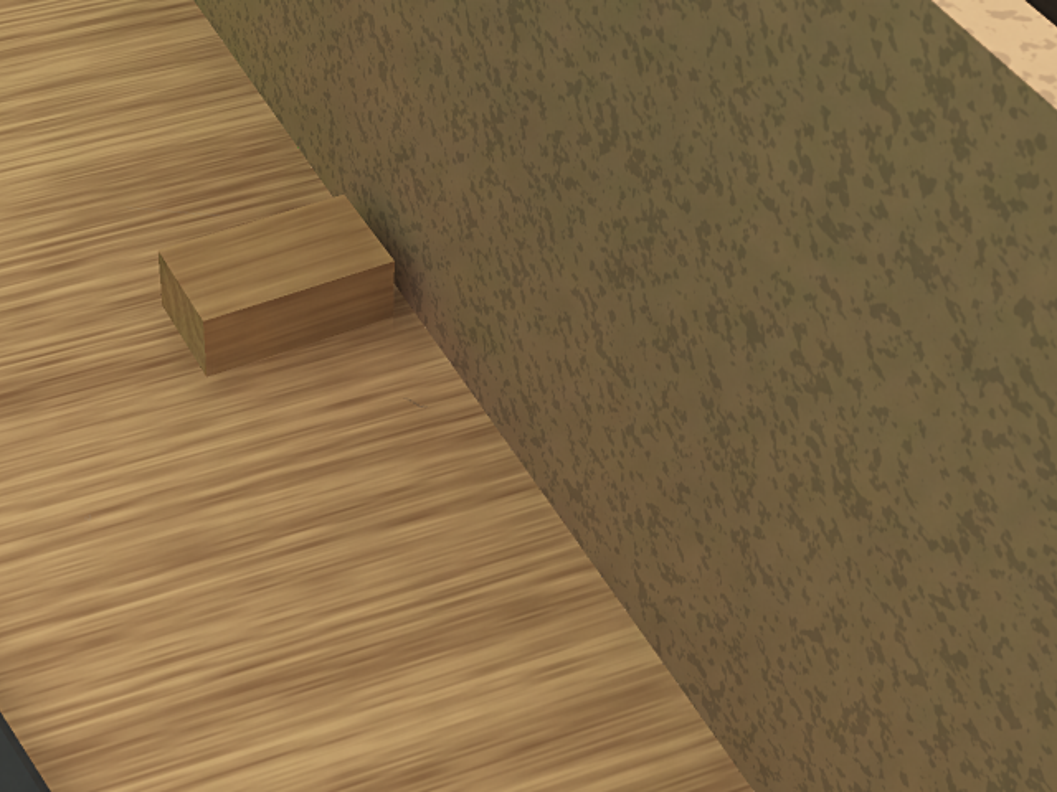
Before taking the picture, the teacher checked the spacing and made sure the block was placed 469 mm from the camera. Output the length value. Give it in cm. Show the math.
Distance from the camera = 46.9 cm (given)
Endpoints: (171, 317), (383, 248)
Span in pixels = √((383 − 171)² + (317 − 248)²) = 223 px
Focal length ≈ 2080 px
True span = distance from the camera × span in pixels / focal length = 46.9 × 223 / 2080 = 5.0 cm
